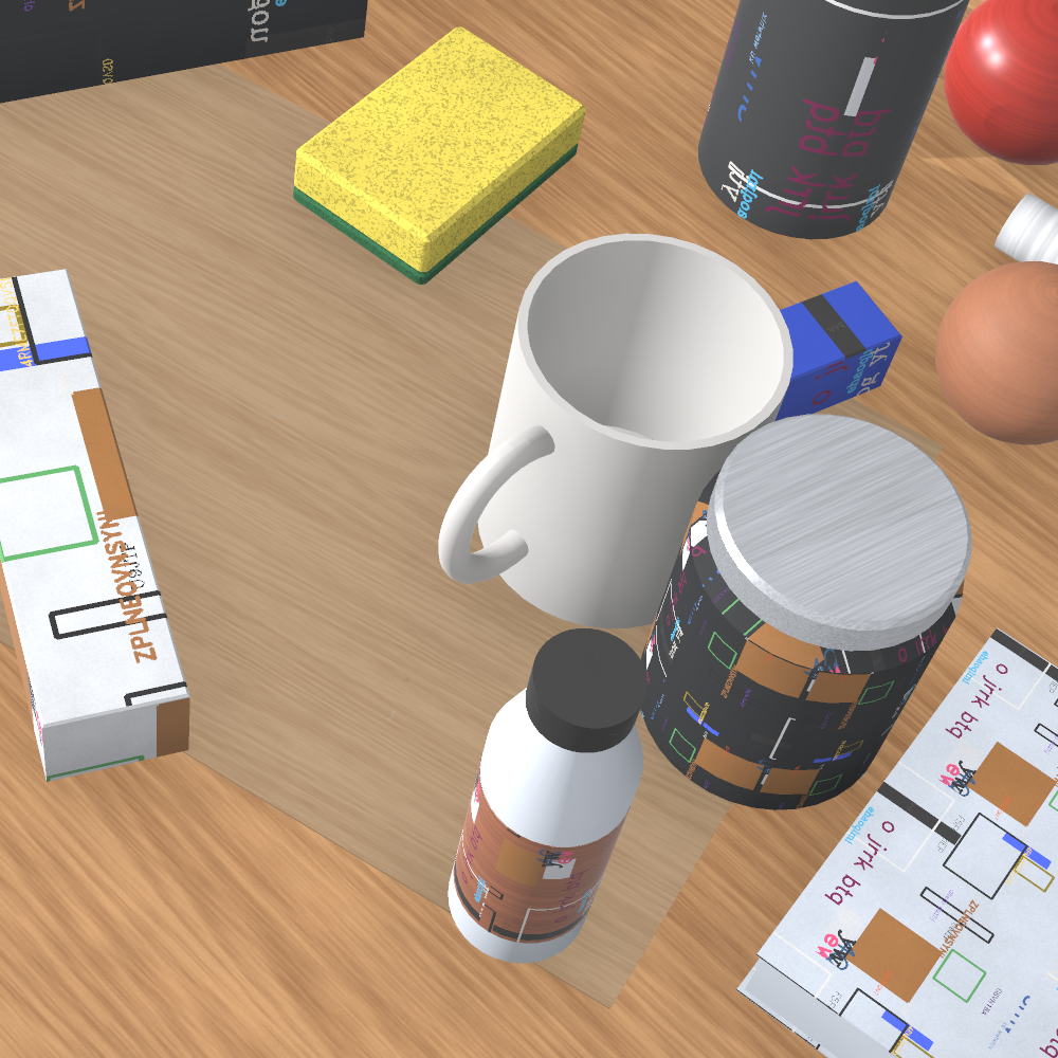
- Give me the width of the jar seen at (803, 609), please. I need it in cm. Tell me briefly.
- Around 8.1 cm across.
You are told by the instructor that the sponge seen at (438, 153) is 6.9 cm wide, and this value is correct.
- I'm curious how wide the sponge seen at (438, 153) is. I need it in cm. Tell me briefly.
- 6.9 cm wide.
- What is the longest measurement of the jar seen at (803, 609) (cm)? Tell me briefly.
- 13 cm.
